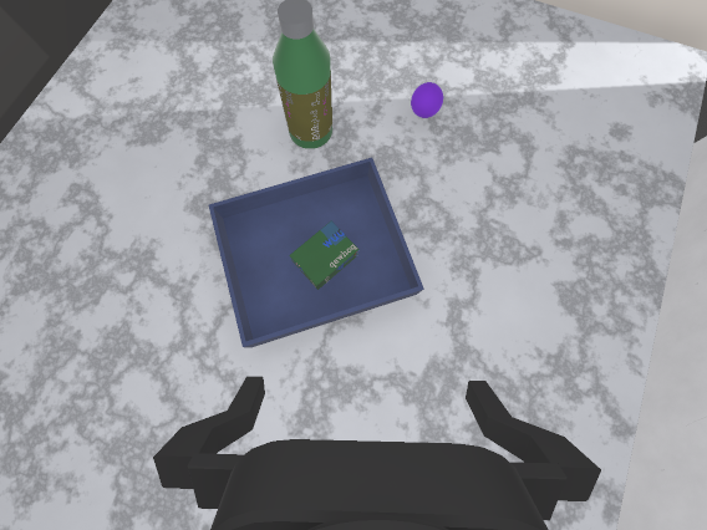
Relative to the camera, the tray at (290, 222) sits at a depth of 37cm.
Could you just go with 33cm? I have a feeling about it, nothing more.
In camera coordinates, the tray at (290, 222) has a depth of 37cm.
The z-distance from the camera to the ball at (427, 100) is 39cm.
